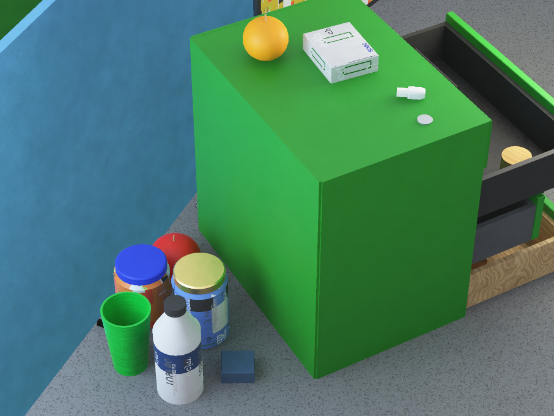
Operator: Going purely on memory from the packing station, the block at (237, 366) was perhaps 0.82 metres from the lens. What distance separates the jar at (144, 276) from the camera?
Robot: 2.04 metres
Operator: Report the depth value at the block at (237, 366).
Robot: 2.02 metres
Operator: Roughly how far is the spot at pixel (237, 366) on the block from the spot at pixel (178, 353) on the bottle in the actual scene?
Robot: 0.12 metres
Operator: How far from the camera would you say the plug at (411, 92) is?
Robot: 1.92 metres
